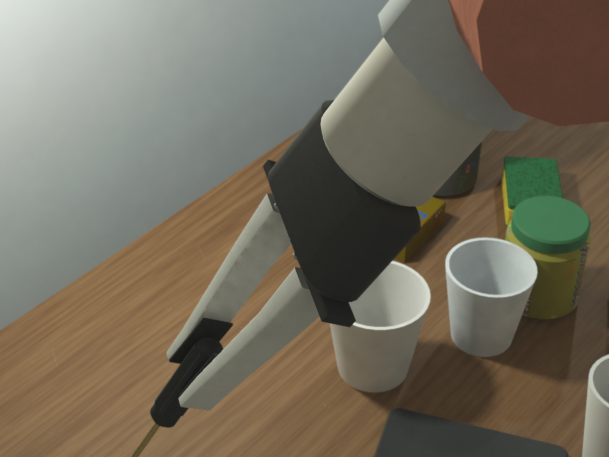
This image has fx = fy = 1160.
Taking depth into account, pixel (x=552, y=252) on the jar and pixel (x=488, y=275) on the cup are 2.5 inches apart.
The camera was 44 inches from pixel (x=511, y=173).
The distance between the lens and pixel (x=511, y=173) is 44 inches.
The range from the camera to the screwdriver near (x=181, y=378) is 23 inches.
